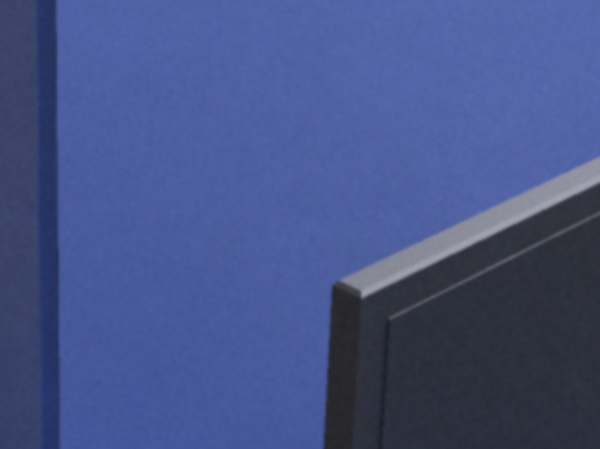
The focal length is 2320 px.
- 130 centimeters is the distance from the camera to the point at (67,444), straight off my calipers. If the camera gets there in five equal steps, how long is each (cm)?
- 26 cm
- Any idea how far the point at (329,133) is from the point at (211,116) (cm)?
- 6.8 cm
